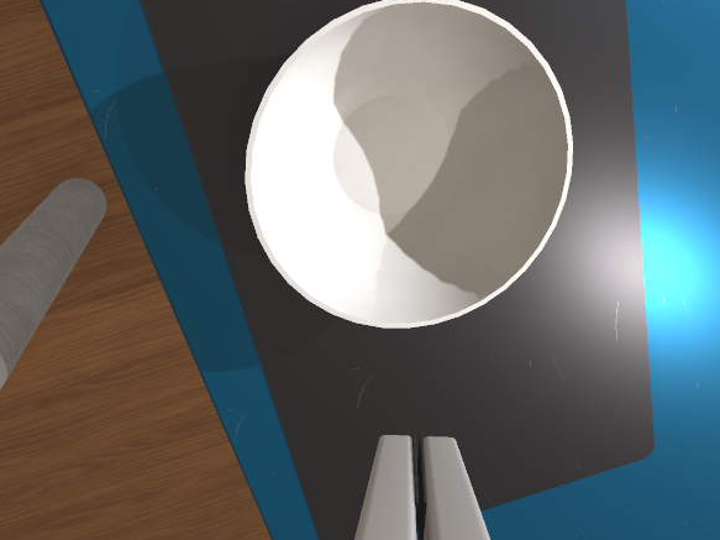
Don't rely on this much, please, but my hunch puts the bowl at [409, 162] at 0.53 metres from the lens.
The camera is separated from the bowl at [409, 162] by 0.405 metres.
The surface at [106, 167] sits 1.14 metres from the camera.
